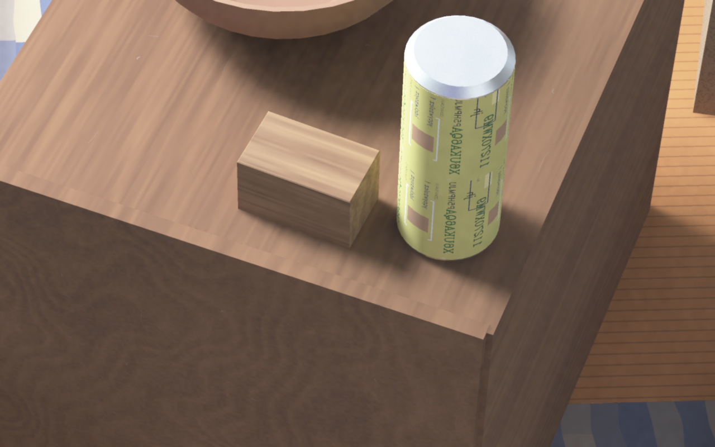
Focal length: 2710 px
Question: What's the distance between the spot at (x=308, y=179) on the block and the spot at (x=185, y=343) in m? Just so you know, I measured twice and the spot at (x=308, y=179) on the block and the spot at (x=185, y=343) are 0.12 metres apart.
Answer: 0.12 metres.

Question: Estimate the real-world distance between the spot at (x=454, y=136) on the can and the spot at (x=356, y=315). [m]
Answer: About 0.11 metres.

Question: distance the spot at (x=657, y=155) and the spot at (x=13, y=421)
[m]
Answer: About 0.39 metres.

